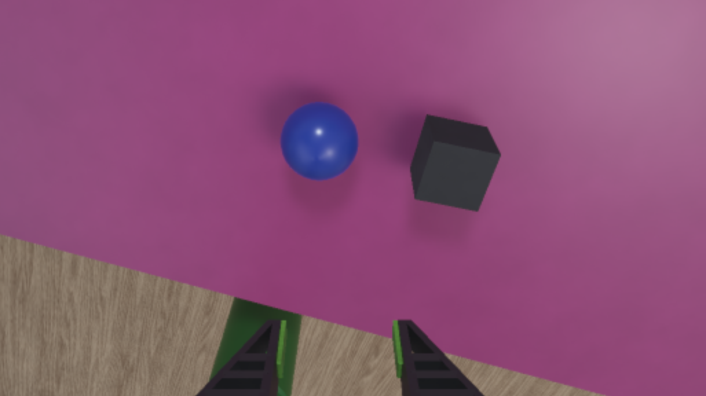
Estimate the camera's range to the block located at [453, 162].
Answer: The range from the camera to the block located at [453, 162] is 36.9 cm.
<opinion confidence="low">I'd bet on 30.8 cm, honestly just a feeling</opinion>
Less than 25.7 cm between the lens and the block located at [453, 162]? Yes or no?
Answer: no
